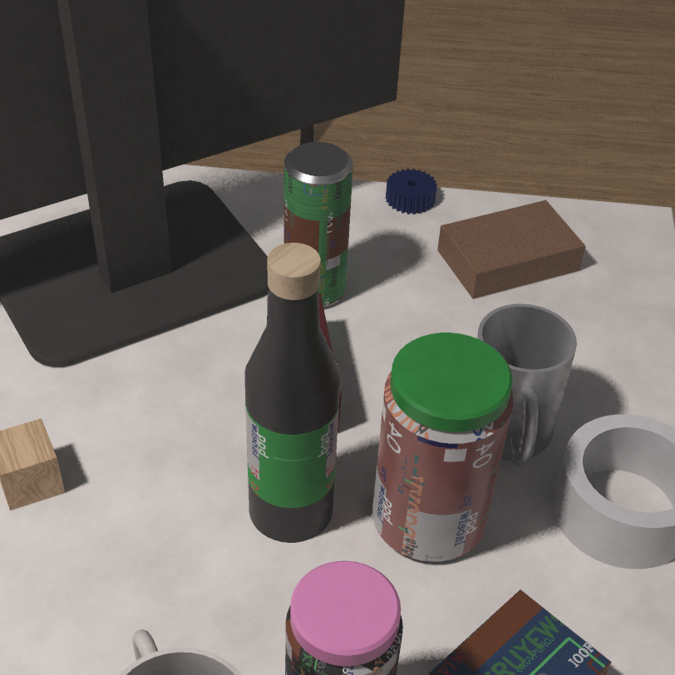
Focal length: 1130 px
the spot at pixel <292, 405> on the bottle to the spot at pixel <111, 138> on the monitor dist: 28.7cm
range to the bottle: 68.6cm
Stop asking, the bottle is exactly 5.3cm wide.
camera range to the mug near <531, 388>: 72.2cm
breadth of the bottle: 5.3cm
